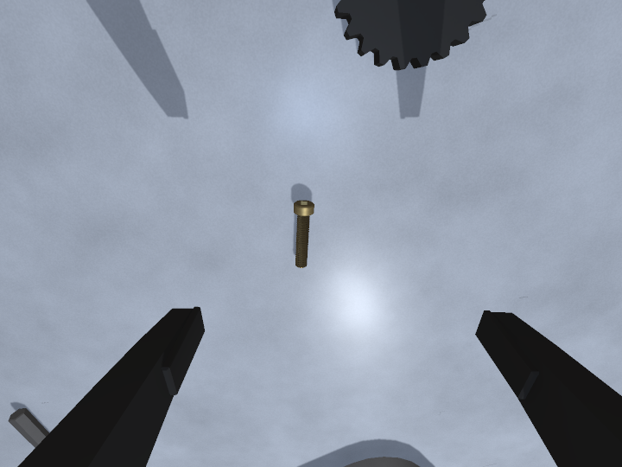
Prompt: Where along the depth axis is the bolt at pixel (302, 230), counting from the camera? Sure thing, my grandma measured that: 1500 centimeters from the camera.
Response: It looks closer to 13.3 centimeters, so I'd double-check that 1500 centimeters.

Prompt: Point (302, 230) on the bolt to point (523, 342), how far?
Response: About 8.8 centimeters

